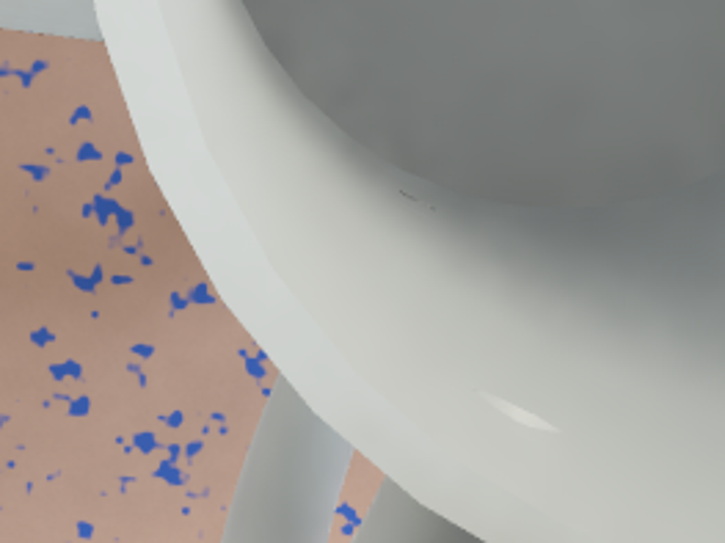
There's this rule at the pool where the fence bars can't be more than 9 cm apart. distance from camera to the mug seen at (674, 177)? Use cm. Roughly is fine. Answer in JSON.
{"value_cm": 20}
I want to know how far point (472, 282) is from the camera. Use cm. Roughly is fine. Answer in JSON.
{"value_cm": 15}
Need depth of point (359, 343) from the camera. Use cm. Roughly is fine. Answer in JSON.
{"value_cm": 10}
